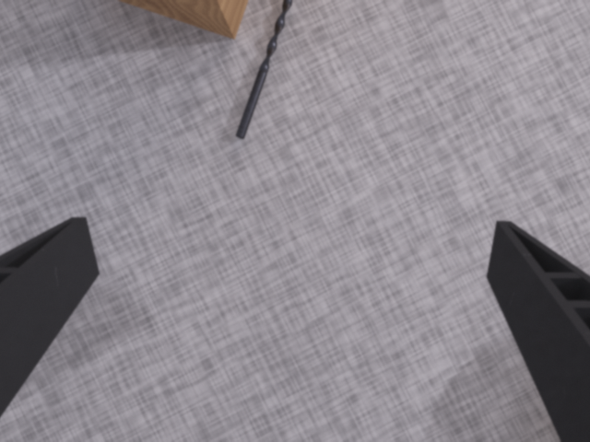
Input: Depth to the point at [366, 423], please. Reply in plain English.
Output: I'd say 0.189 meters.
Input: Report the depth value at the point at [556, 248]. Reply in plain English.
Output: 0.187 meters from the camera.
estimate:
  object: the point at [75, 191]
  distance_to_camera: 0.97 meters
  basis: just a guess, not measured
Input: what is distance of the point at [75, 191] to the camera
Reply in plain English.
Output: Its depth is about 0.199 meters.
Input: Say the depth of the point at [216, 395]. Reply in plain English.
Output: It's 0.193 meters away.
